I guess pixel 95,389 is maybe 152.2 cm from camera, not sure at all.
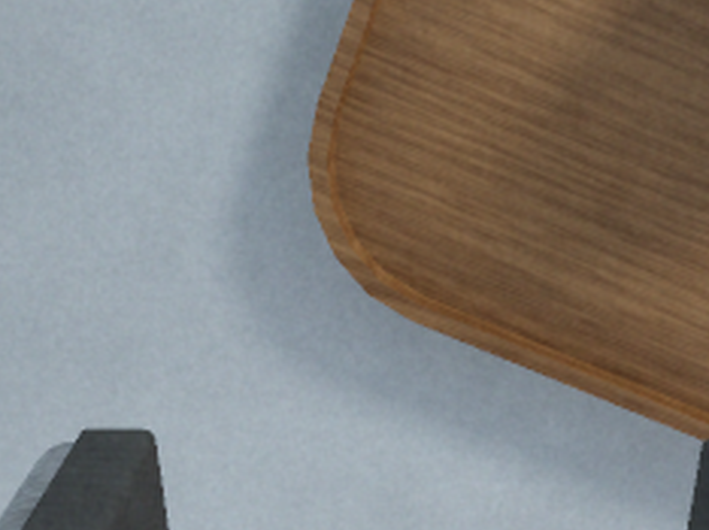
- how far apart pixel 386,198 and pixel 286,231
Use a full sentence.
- The Euclidean distance from pixel 386,198 to pixel 286,231 measures 2 cm.
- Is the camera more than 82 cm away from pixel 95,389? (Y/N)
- N
